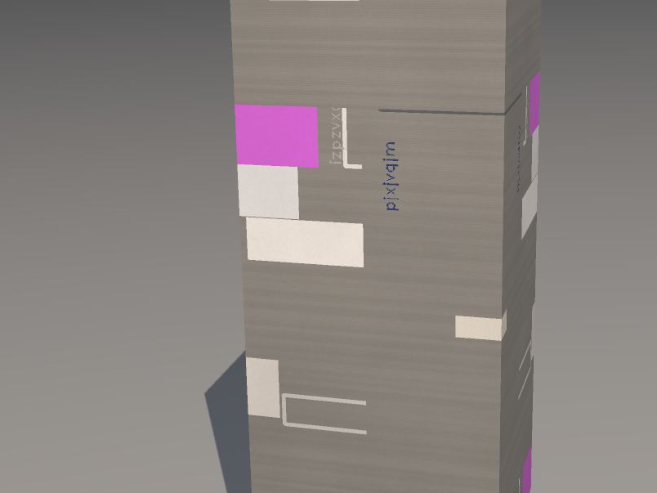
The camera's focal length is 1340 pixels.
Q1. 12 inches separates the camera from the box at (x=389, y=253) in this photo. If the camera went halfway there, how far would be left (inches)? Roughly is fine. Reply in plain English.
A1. It works out to 6 inches.

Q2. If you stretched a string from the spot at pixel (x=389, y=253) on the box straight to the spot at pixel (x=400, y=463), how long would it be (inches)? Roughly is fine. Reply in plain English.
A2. Straight line: 2 inches.

